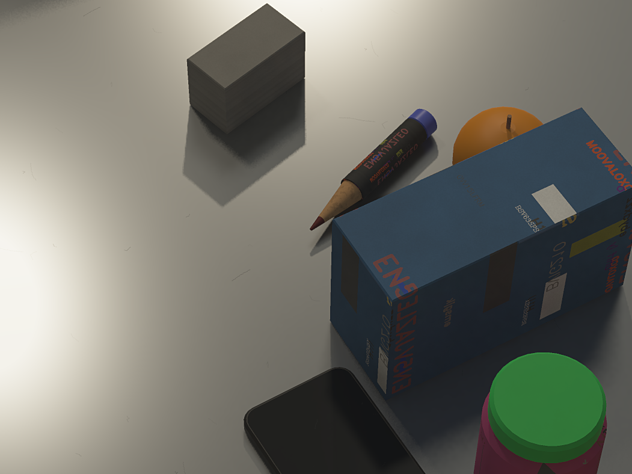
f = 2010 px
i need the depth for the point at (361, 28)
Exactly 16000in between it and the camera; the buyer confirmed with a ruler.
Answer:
16000in can't be right. It looks like about 50.1in.
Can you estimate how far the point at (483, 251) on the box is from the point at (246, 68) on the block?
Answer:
around 8.8in
